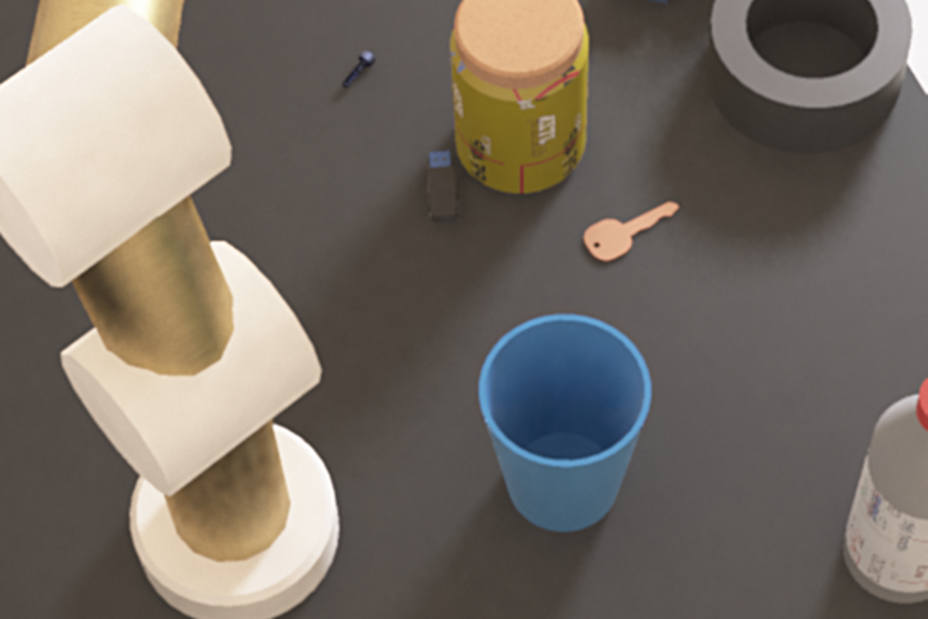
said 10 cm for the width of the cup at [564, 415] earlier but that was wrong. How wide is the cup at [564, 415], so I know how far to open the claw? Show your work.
Distance from the camera ≈ 115.8 cm
Edge pixels: (479, 390), (633, 447)
Size in the image = √((633 - 479)² + (447 - 390)²) = 164 px
Focal length ≈ 2300 px
Actual size = distance from the camera · size in the image / focal length = 115.8 · 164 / 2300 = 8.3 cm
